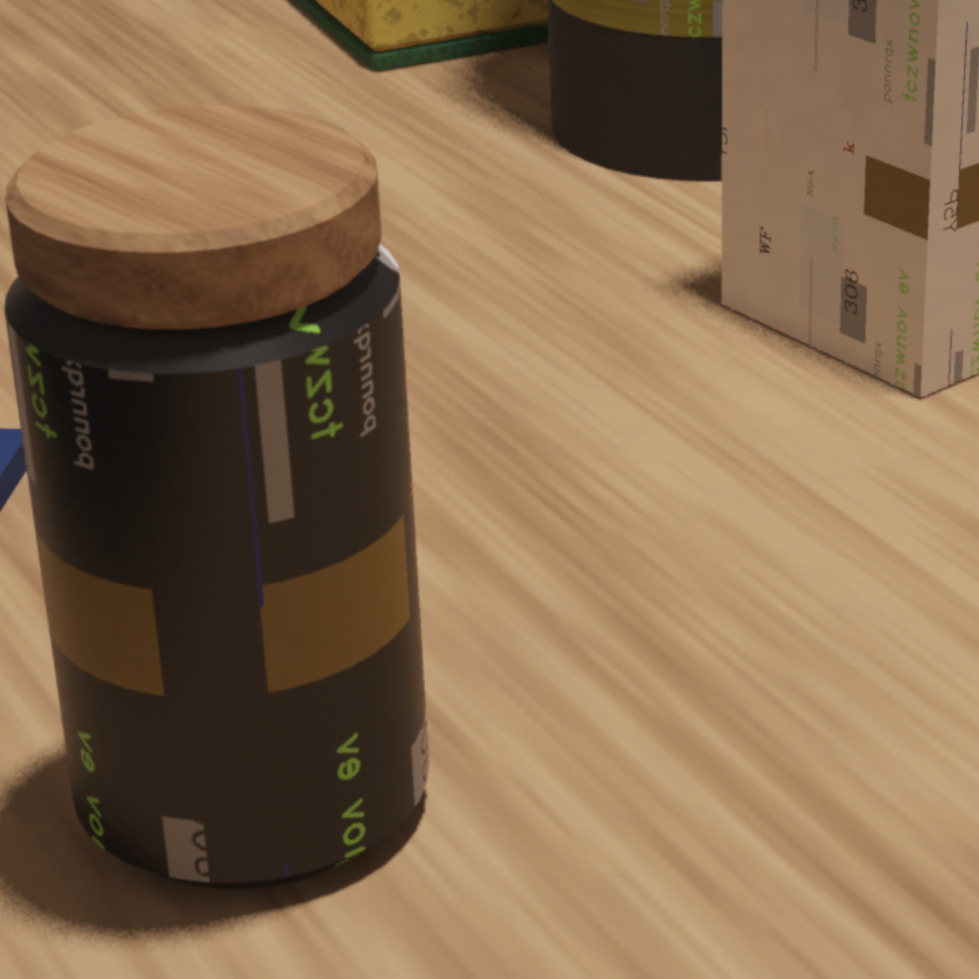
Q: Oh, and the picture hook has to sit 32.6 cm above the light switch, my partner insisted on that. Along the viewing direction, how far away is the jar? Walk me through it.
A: True span ≈ 5.9 cm
Opposite edges: (34, 522), (411, 471)
Apparent span = √((411 − 34)² + (522 − 471)²) = 380 px
Focal length ≈ 2620 px
Distance from the camera = focal length × true span ÷ apparent span = 2620 × 5.9 ÷ 380 = 40.7 cm
